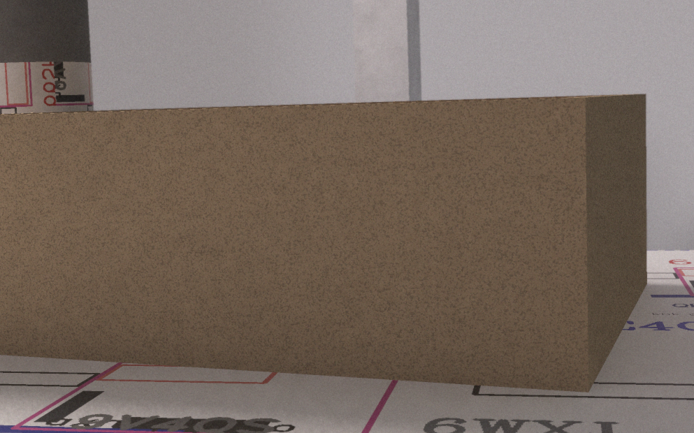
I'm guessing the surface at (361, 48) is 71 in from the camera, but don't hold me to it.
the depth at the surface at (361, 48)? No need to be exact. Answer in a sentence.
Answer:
Its depth is about 97 in.
